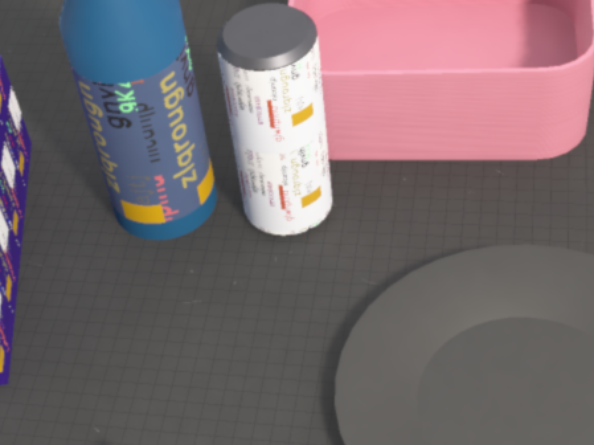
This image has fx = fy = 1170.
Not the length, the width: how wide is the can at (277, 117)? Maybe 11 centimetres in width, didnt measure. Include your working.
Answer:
Depth ≈ 63.6 cm
Edges: (230, 125), (322, 114)
Apparent size = √((322 − 230)² + (125 − 114)²) = 93 px
Physical size = depth × apparent size / focal length = 63.6 × 93 / 1170 = 5.1 cm
